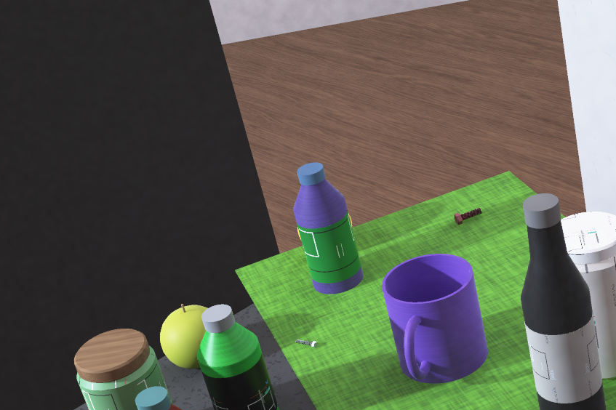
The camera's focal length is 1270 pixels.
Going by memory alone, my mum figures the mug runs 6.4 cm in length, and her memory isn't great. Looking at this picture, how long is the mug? About 13.3 cm.
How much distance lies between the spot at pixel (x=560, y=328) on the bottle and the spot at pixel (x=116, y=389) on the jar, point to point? About 41.9 cm.
